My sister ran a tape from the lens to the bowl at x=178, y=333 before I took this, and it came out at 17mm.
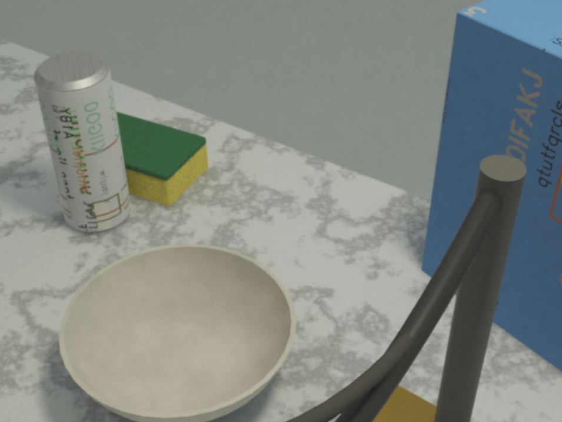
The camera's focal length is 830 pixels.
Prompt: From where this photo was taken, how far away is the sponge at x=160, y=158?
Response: 665mm

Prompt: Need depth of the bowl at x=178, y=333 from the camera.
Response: That 17mm doesn't fit this picture. I'd estimate 555mm.

